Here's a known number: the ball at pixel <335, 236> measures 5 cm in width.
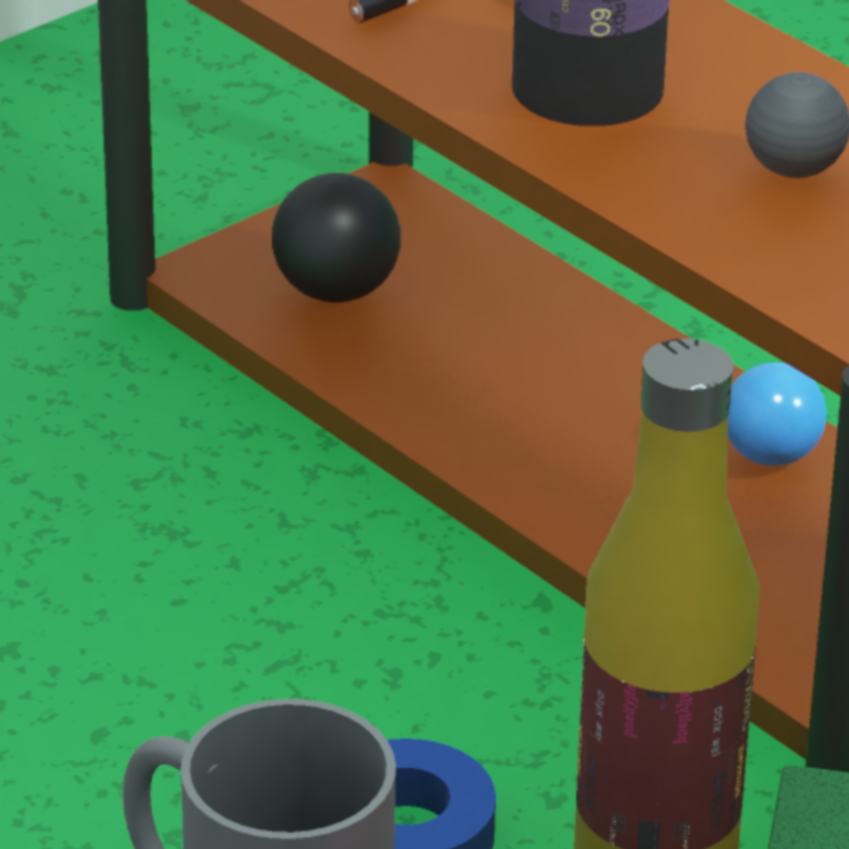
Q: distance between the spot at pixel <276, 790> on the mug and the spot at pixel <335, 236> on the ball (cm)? 34 cm.
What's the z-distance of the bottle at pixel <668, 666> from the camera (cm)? 119 cm.
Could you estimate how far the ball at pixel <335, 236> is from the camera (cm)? 149 cm.
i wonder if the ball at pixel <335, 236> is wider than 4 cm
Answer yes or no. Yes.
